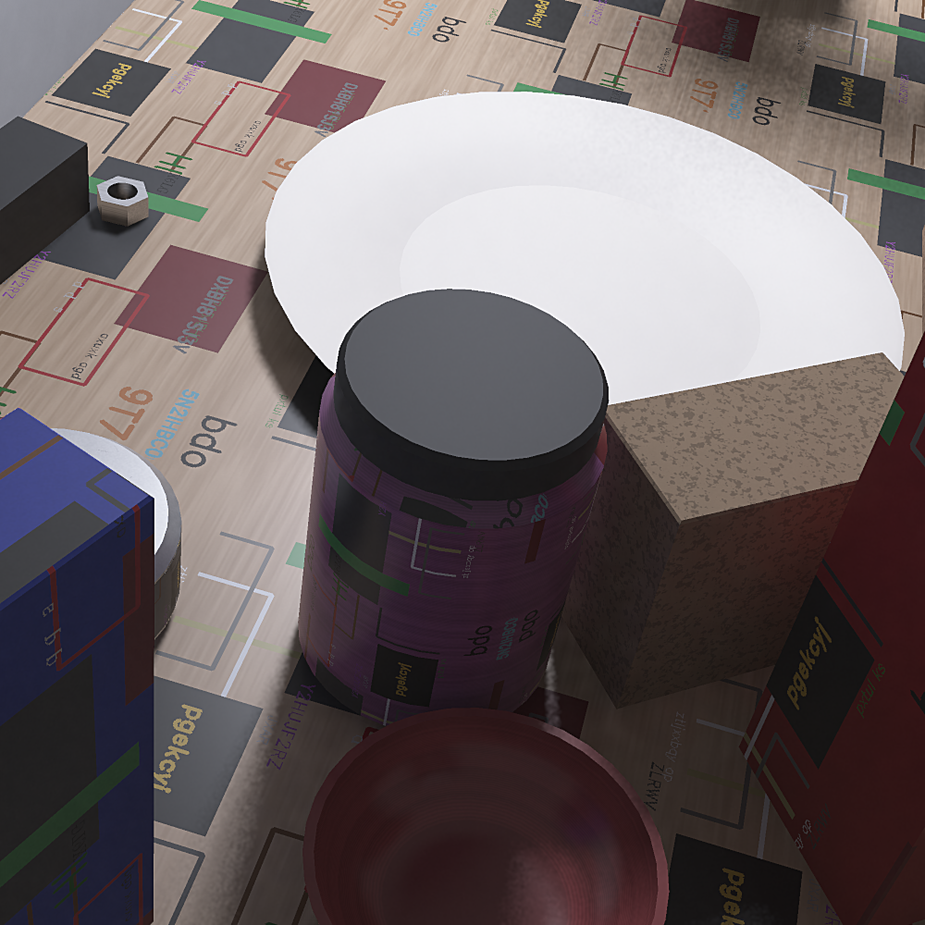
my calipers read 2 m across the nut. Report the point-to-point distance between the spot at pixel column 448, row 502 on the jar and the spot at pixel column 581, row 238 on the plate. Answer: ~29.3 centimeters.
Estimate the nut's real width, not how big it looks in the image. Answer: About 2 centimeters, going by the photo. Is 2 m a typo?
